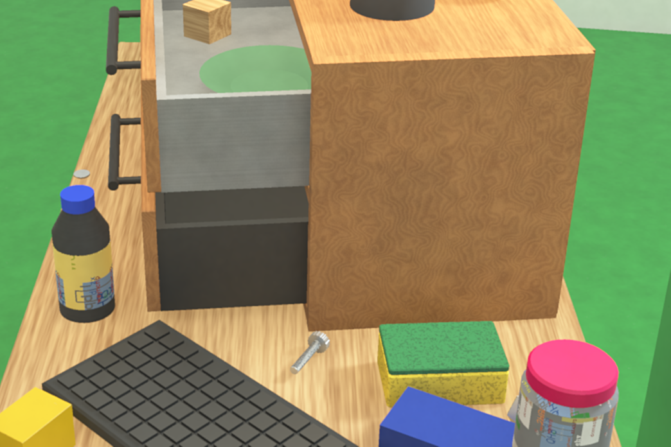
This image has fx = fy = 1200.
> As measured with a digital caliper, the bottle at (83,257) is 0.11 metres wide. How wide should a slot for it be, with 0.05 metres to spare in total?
Going by the figure you gave, it's 0.16 metres.
